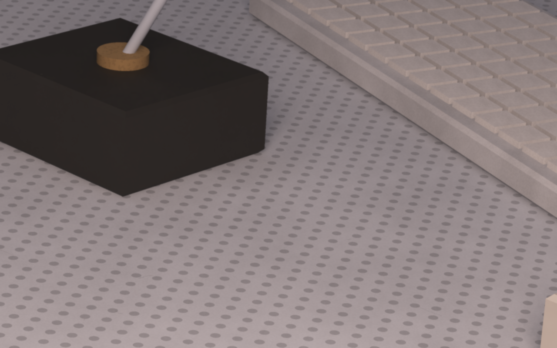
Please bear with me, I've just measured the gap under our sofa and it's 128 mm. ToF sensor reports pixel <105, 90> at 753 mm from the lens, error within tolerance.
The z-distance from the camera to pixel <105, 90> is 753 mm.
